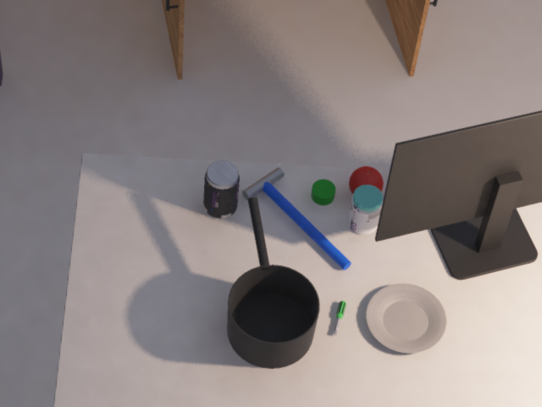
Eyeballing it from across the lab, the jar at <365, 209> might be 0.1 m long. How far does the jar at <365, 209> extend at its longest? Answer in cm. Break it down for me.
Depth ≈ 358.5 cm
Endpoints: (360, 233), (370, 185)
Apparent size = √((370 − 360)² + (233 − 185)²) = 49 px
Focal length ≈ 1550 px
True size = depth × apparent size / focal length = 358.5 × 49 / 1550 = 11.3 cm
